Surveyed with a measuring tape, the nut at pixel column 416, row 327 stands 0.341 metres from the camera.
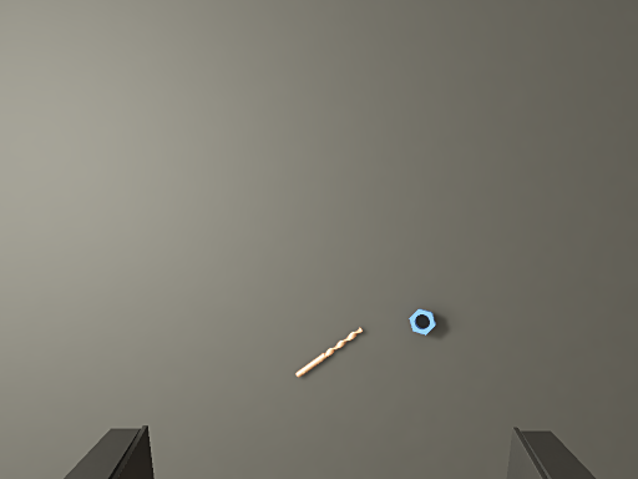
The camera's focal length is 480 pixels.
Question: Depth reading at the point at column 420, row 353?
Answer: Approx. 0.347 metres

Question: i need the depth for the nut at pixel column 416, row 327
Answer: 0.341 metres

